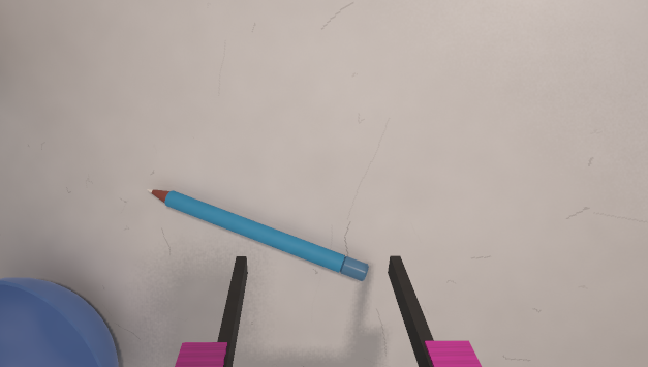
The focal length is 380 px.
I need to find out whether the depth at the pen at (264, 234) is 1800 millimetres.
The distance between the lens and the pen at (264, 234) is 210 millimetres.
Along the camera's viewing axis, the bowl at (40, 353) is 292 millimetres out.
